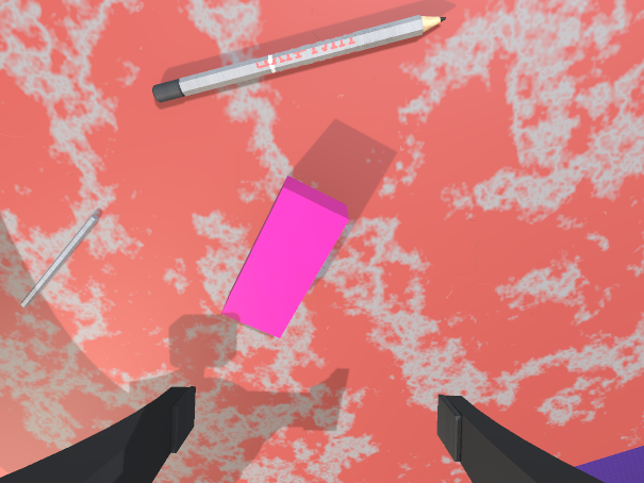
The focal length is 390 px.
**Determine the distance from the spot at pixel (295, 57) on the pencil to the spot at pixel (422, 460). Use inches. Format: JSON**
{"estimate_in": 11.9}

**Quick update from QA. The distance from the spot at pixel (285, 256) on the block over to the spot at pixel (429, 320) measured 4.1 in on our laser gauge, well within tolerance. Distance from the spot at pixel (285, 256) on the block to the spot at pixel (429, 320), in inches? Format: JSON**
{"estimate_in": 4.1}

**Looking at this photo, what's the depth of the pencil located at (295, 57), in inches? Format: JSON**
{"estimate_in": 7.1}

